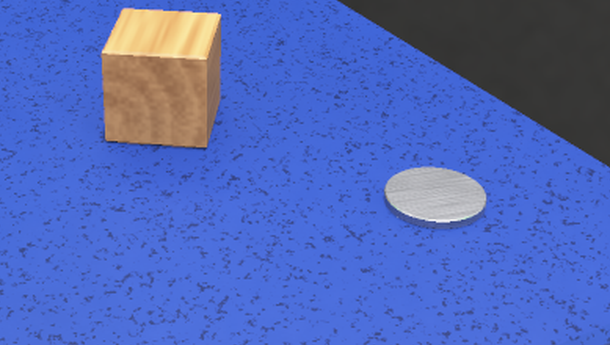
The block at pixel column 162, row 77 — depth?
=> Approximately 25.8 cm.
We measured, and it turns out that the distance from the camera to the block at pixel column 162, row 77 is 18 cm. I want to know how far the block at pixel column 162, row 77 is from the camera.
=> 18 cm.
